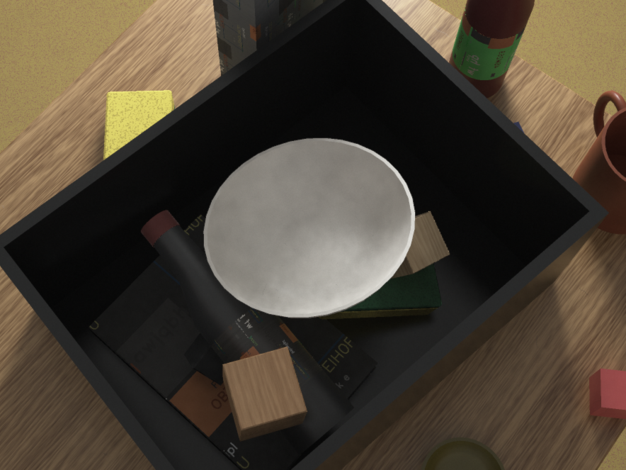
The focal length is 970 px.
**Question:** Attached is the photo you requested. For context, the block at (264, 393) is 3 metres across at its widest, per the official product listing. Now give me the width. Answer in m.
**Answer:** It looks closer to 0.054 metres, so I'd double-check that 3 metres.

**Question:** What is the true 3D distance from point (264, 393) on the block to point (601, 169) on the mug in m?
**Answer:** Around 0.387 metres.

